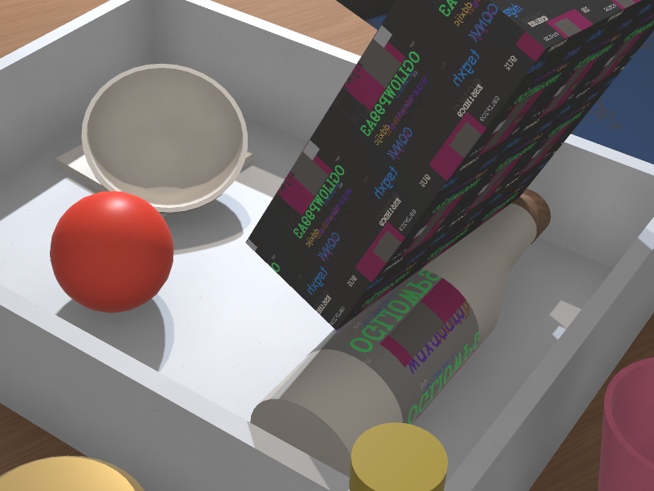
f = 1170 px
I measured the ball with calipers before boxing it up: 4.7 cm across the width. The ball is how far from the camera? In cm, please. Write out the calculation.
True size = 4.7 cm (your figure)
Opposite edges: (50, 252), (172, 252)
Size in pixels = 172 - 50 = 122 px
Distance from the camera = focal length * true size / size in pixels = 1170 * 4.7 / 122 = 45.1 cm
